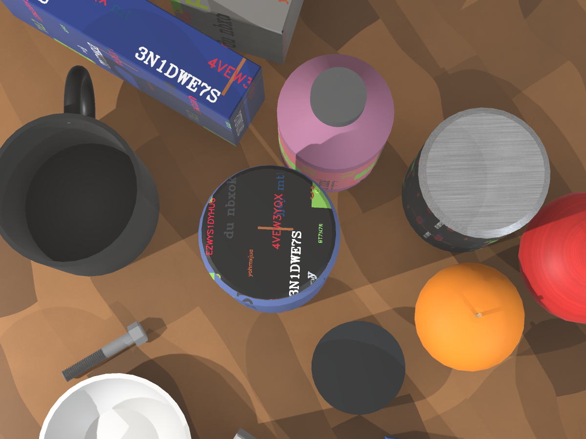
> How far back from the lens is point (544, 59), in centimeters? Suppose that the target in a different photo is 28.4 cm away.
About 78.4 centimeters.
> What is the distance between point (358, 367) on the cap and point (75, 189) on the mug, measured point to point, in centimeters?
About 21.4 centimeters.
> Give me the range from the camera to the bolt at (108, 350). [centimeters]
About 75.4 centimeters.
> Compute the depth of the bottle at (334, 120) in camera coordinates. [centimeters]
About 63.1 centimeters.
